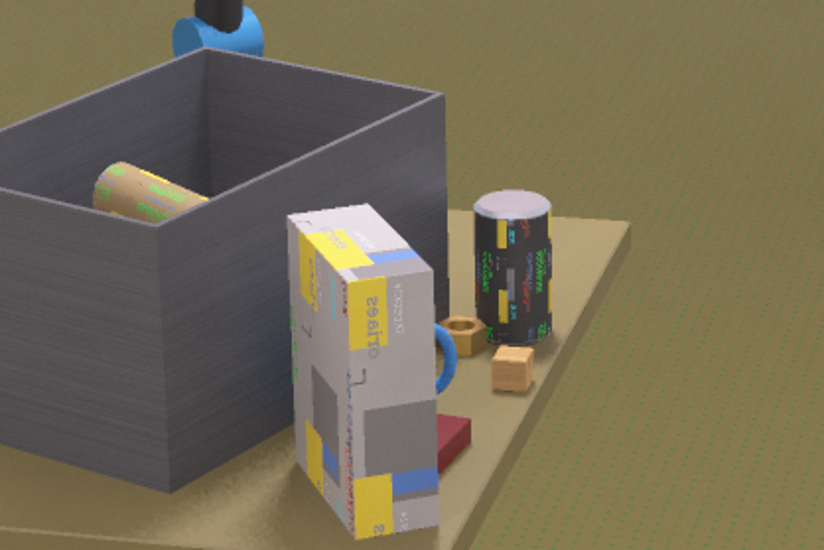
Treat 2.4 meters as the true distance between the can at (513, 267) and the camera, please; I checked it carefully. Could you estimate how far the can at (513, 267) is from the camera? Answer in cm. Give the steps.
Distance from the camera ≈ 240.0 cm (given)
Answer: 240.0 cm
